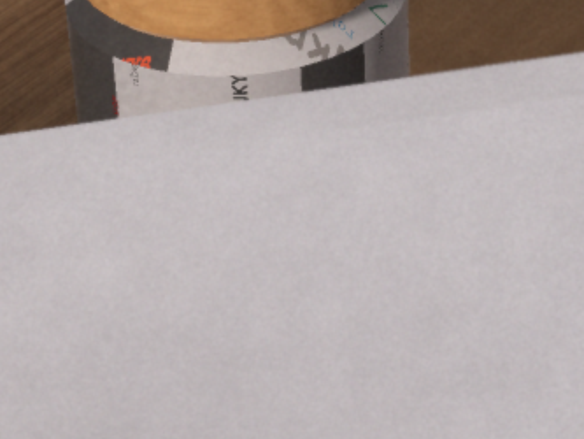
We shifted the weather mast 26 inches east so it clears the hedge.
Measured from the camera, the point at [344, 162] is 13 inches away.
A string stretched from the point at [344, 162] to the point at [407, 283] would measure 1 inch.
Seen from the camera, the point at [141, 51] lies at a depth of 22 inches.
